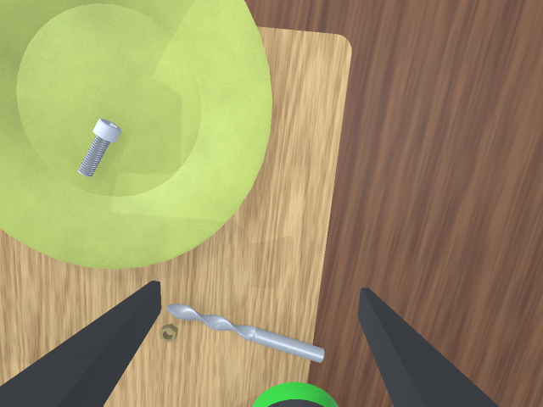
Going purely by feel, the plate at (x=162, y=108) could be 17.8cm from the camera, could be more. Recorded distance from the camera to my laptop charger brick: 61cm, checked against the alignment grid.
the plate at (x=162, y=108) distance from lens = 19.2cm
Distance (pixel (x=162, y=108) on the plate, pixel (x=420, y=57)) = 14.2cm
